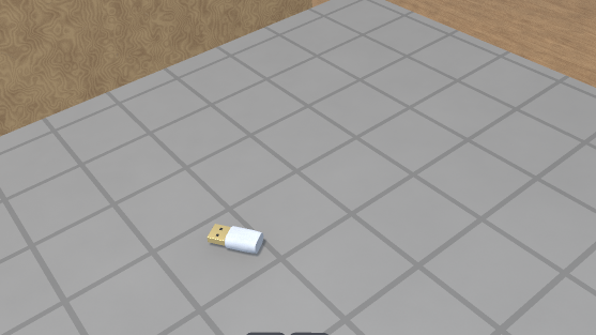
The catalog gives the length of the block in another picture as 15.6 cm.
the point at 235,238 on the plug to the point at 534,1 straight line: 237.4 cm.
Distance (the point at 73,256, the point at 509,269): 25.7 cm.
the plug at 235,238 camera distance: 35 cm.
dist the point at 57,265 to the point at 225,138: 14.9 cm.
